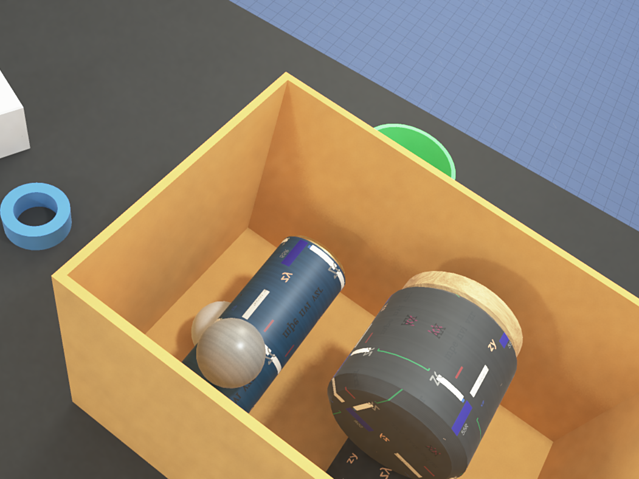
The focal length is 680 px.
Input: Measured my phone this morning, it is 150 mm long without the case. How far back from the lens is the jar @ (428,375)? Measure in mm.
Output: 352 mm
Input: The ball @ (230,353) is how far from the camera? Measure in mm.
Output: 369 mm
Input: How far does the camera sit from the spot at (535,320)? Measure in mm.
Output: 447 mm
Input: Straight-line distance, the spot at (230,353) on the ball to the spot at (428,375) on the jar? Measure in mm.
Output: 106 mm
